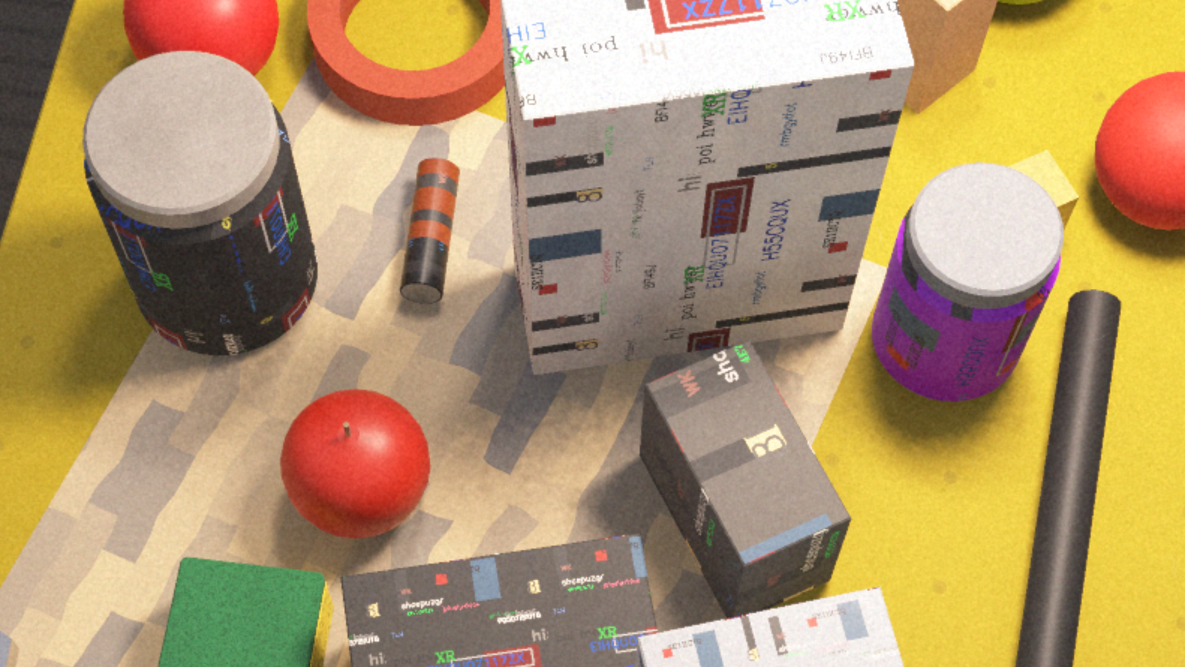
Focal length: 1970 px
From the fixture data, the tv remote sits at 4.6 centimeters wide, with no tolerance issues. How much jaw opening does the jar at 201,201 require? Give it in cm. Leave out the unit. 8.5
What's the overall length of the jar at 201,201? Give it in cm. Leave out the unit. 14.4
